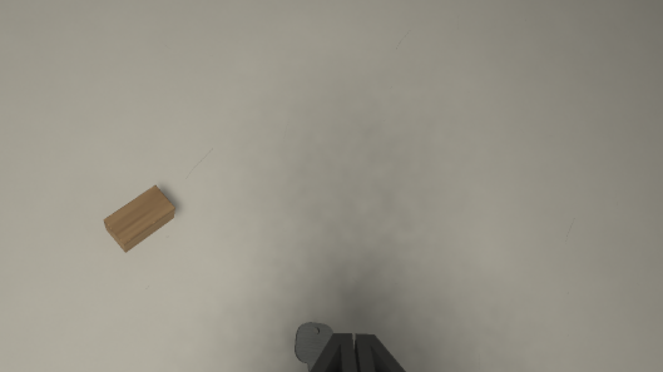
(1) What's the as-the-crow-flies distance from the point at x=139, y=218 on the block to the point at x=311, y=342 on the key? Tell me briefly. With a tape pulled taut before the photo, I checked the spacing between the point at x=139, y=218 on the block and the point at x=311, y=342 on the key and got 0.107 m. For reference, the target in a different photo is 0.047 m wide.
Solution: Straight line: 0.107 m.
